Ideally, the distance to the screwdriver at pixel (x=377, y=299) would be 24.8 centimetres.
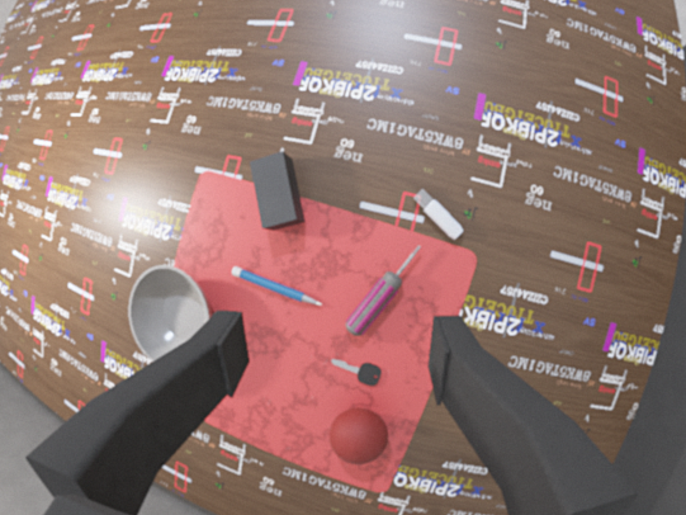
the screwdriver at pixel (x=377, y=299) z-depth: 32.7 centimetres
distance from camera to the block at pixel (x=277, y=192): 33.3 centimetres
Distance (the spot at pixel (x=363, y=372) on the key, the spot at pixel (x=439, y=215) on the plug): 16.7 centimetres
